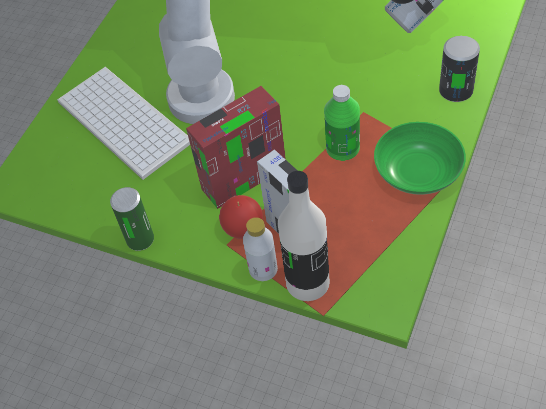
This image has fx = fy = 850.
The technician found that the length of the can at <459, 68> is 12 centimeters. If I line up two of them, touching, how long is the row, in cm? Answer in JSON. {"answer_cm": 24}
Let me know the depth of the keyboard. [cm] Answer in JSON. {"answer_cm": 160}
